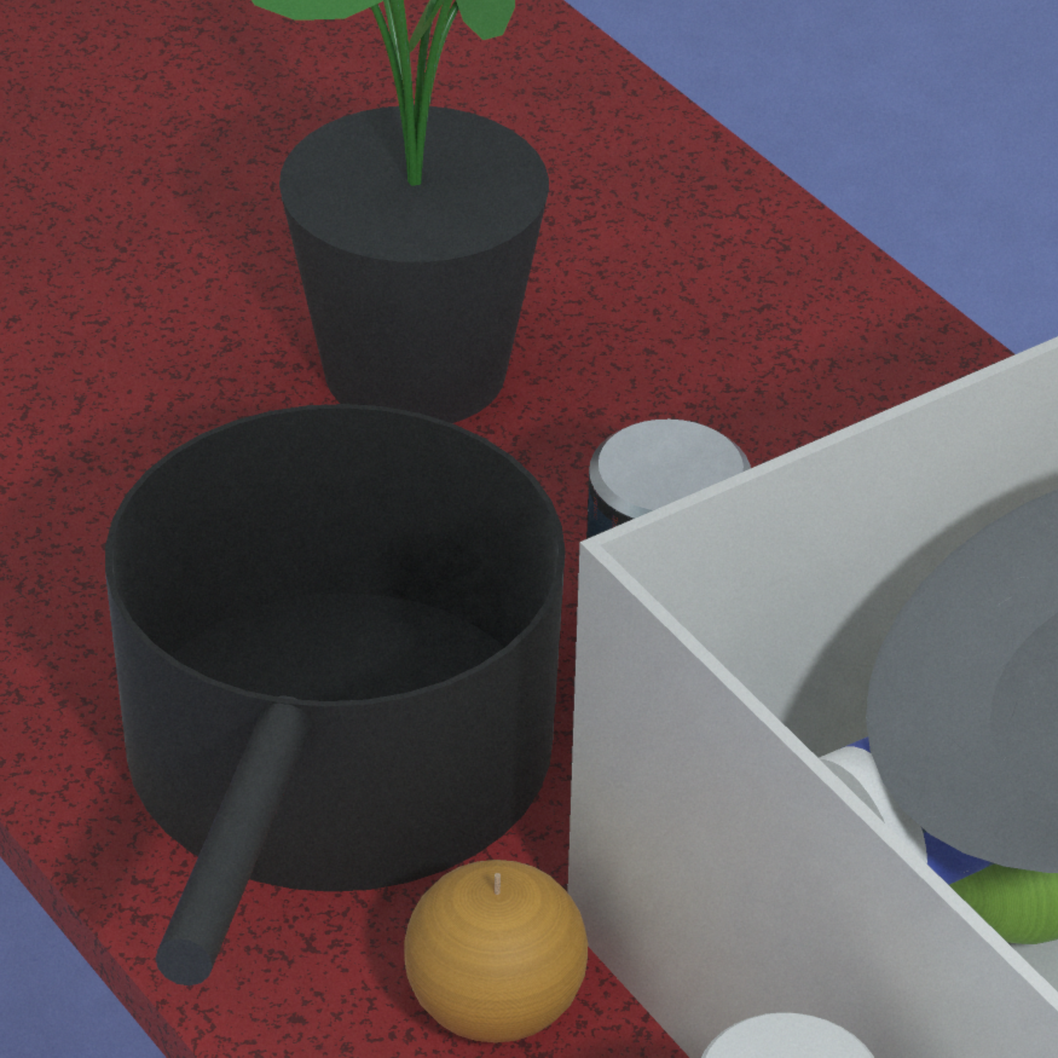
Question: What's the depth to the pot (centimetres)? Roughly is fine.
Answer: Around 171 centimeters.

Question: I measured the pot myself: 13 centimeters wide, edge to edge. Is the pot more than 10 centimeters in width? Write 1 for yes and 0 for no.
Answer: 1

